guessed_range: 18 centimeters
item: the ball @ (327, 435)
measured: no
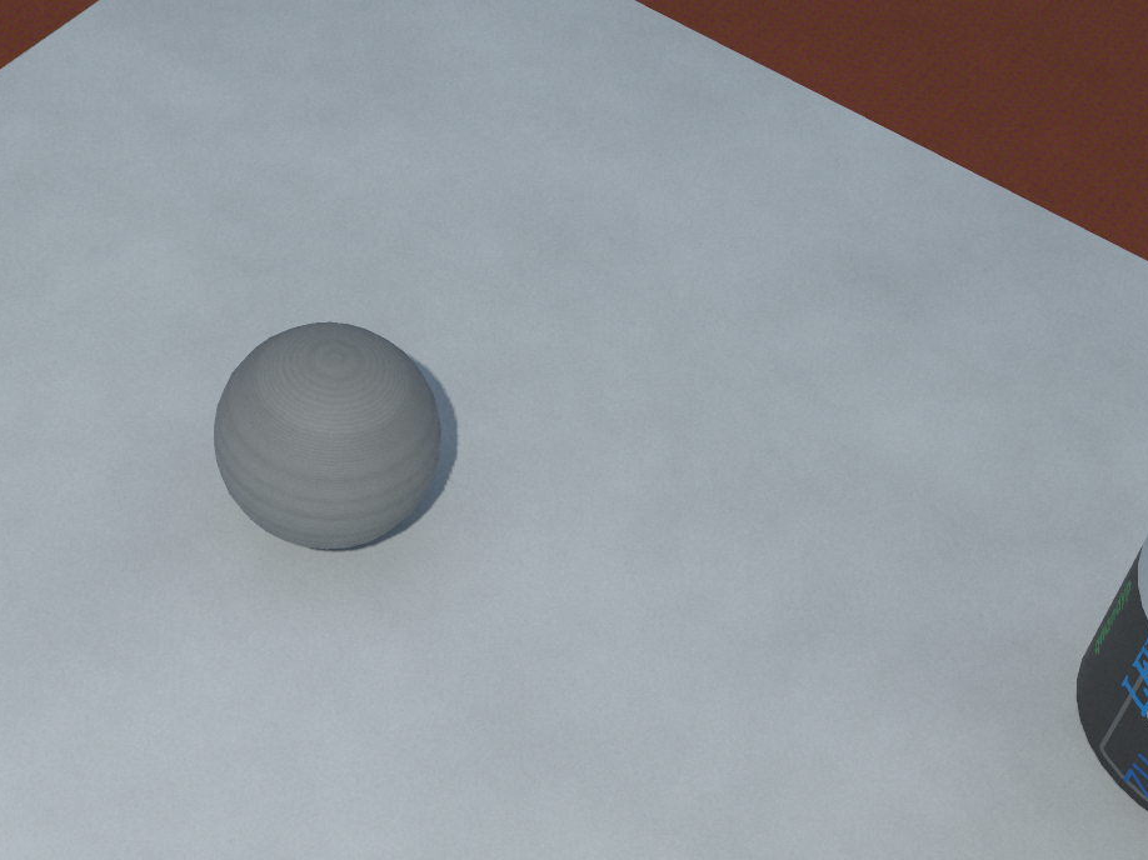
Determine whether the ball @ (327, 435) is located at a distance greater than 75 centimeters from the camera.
No
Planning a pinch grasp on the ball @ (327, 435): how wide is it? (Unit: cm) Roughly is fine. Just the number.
5
